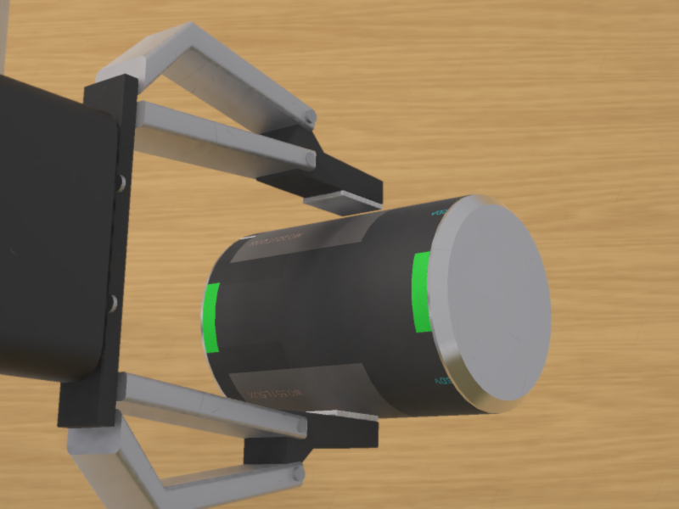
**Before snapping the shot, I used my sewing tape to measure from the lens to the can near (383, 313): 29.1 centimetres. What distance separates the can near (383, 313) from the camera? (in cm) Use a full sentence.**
Along the camera's viewing axis, the can near (383, 313) is 29.1 cm out.

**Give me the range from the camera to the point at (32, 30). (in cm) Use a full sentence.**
The camera sees the point at (32, 30) at a depth of 127.1 cm.

